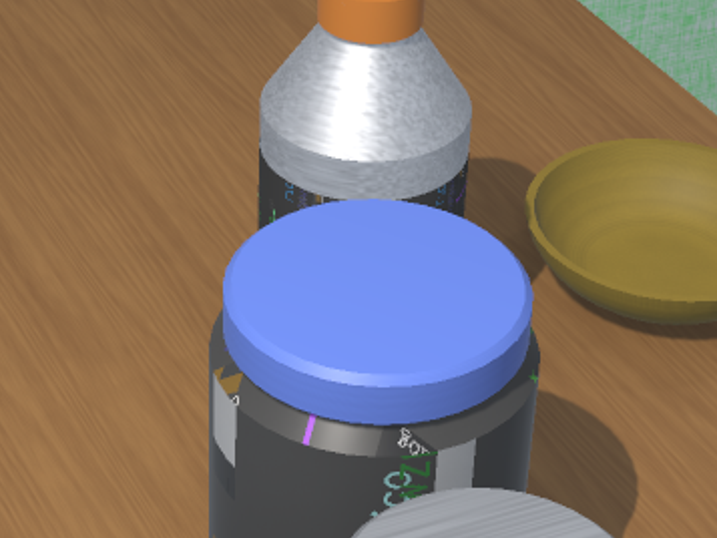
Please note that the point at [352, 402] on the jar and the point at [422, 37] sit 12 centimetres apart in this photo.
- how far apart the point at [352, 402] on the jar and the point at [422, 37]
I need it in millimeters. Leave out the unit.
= 120
